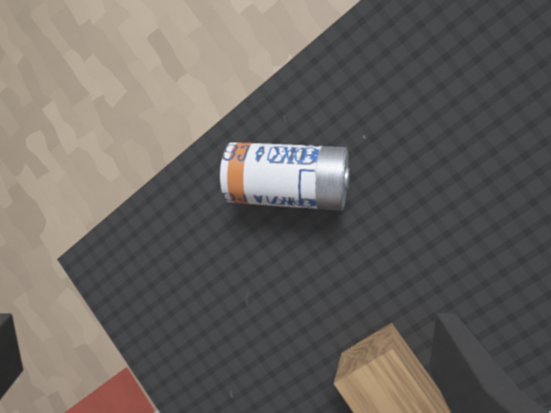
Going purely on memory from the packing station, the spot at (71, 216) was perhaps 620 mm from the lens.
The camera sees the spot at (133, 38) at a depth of 1074 mm.
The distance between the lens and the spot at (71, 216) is 1148 mm.
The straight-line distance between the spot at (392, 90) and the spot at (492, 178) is 55 mm.
